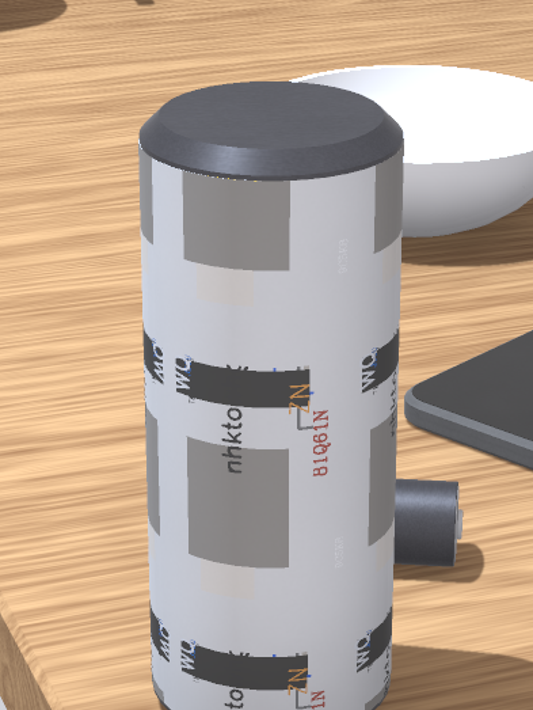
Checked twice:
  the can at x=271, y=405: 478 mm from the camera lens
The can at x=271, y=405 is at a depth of 478 mm.
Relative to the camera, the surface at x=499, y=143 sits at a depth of 847 mm.
